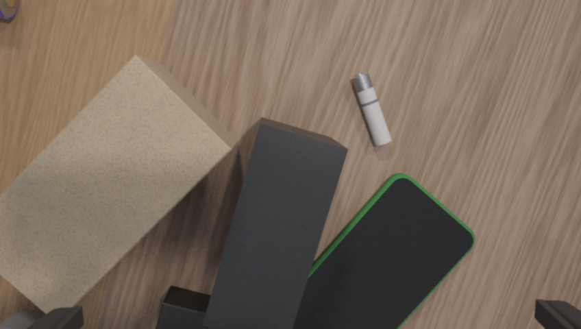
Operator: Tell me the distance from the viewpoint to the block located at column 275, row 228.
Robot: About 228 millimeters
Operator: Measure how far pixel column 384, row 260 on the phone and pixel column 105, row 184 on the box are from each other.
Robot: About 173 millimeters
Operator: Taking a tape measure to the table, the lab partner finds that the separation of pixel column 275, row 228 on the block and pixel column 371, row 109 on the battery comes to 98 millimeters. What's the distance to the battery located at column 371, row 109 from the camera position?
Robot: About 276 millimeters
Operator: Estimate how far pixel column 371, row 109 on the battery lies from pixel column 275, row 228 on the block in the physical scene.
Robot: 98 millimeters
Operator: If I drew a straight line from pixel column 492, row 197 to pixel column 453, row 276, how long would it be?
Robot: About 58 millimeters
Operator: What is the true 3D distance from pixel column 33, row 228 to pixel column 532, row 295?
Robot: About 309 millimeters
